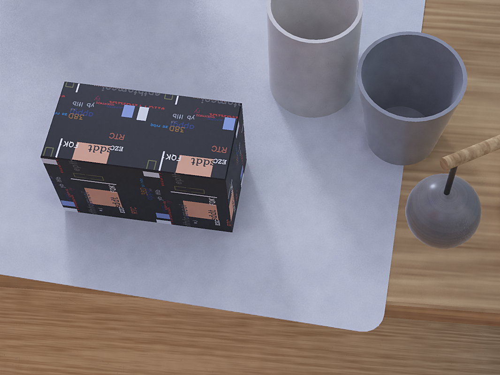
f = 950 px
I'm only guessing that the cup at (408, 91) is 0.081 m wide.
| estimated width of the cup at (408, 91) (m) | 0.075 |
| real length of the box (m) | 0.146 |
